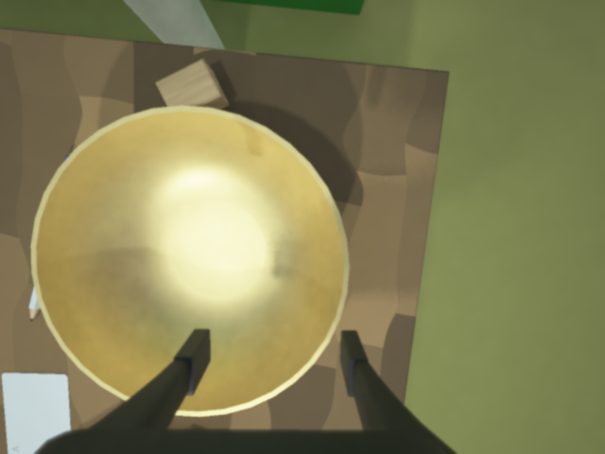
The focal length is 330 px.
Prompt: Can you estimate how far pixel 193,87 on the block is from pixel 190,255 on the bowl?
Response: Straight line: 0.123 m.

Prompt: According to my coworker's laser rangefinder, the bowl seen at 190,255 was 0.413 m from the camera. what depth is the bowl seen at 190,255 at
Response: 0.413 m.

